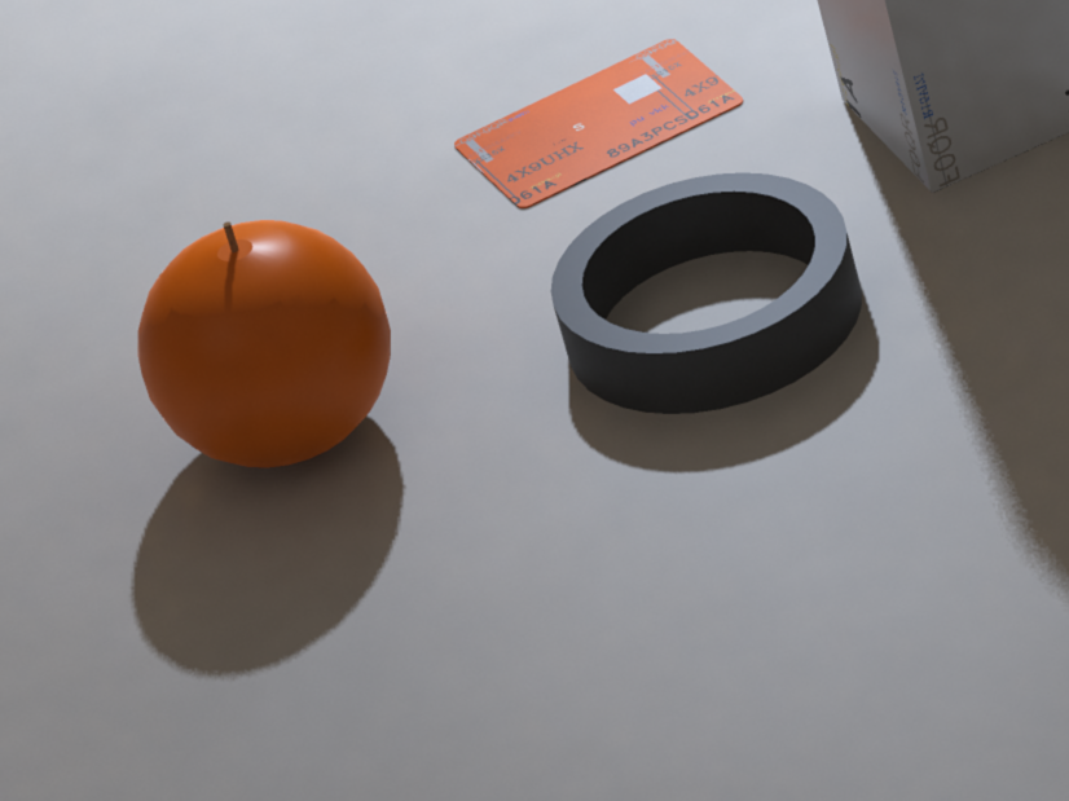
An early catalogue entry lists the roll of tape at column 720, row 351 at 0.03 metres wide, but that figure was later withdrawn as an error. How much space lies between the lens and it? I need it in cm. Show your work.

True size ≈ 9.5 cm
Opposite edges: (560, 332), (852, 255)
Apparent size = √((852 − 560)² + (332 − 255)²) = 302 px
Focal length ≈ 7180 px
Depth = focal length × true size / apparent size = 7180 × 9.5 / 302 = 225.9 cm
